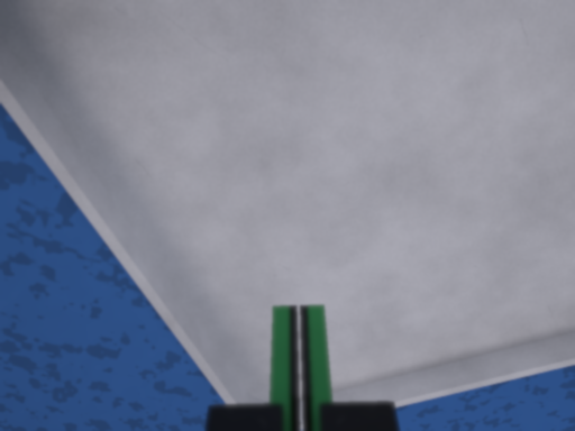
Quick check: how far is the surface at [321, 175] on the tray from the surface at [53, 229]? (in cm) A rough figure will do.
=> 12
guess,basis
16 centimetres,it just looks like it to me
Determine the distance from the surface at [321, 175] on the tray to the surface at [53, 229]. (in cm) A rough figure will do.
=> 12
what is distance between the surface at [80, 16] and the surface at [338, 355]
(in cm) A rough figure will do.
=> 21
